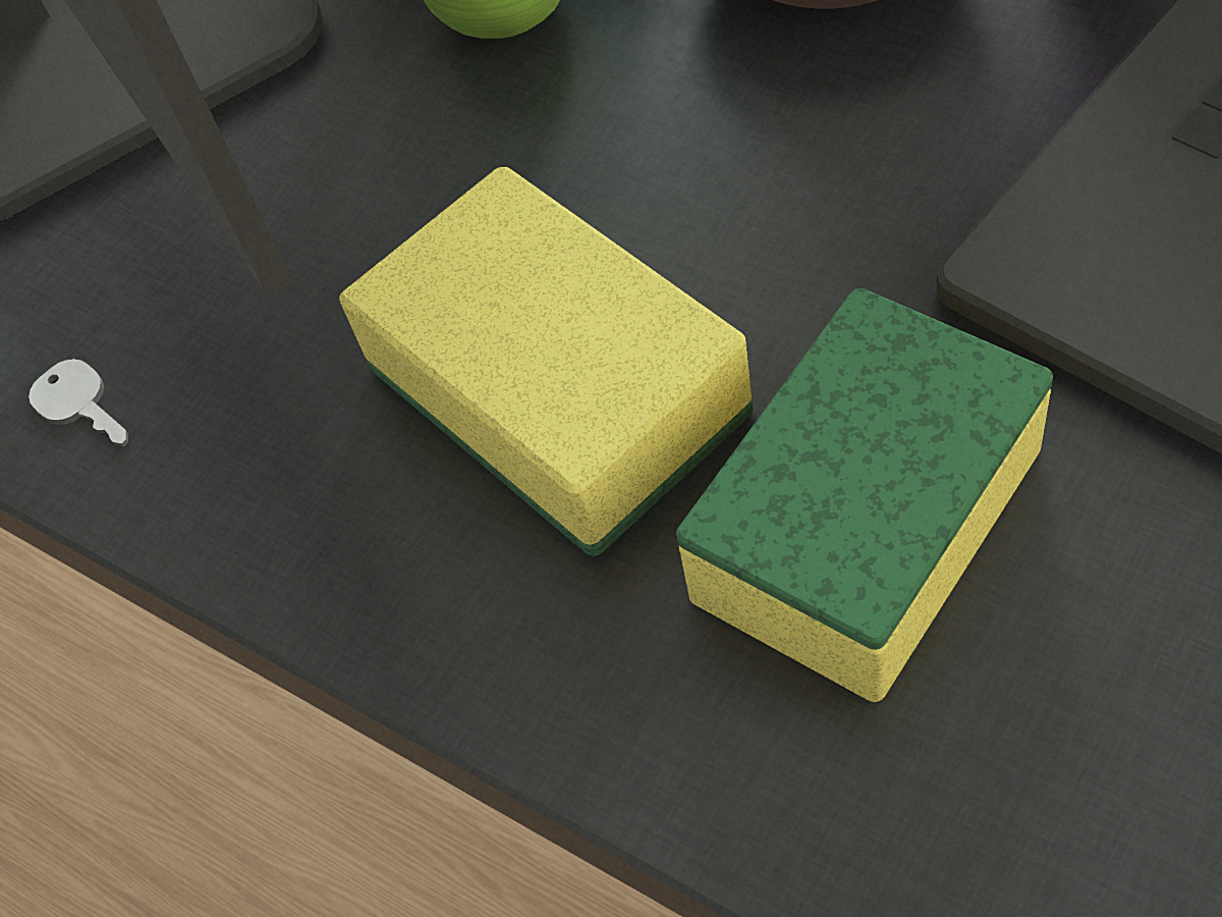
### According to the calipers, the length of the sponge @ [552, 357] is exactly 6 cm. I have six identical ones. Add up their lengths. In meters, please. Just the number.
0.36

